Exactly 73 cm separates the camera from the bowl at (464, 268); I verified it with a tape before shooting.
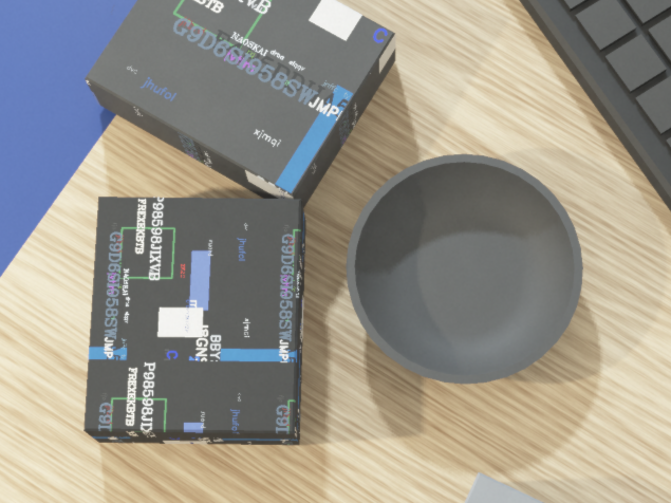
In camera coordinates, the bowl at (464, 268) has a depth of 73 cm.
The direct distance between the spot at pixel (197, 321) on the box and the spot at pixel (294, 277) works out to 4 cm.
